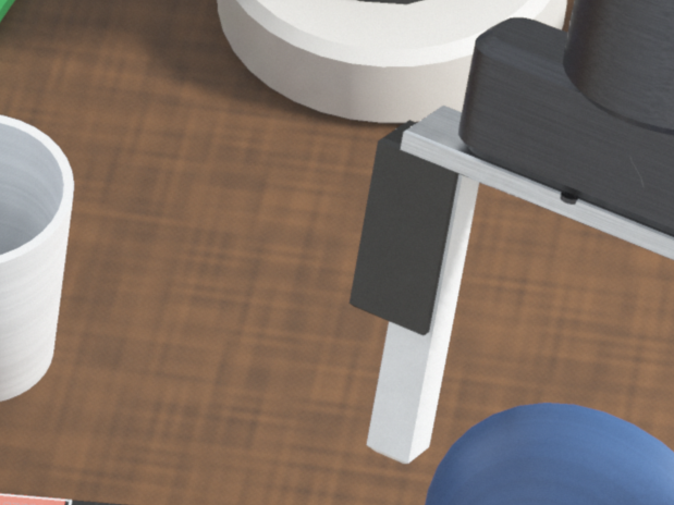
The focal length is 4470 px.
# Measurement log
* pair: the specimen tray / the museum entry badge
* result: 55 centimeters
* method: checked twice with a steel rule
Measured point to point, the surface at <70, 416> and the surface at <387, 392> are 28.9 centimeters apart.
